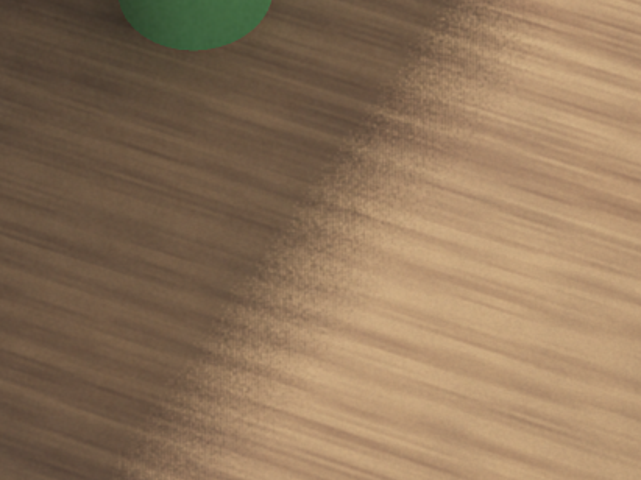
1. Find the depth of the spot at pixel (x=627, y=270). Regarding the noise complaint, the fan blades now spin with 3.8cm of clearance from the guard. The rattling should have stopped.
Approximately 105.2cm.
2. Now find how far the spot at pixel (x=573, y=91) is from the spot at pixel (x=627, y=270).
Approximately 6.4cm.
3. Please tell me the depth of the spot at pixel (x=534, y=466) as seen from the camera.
Approximately 101.5cm.
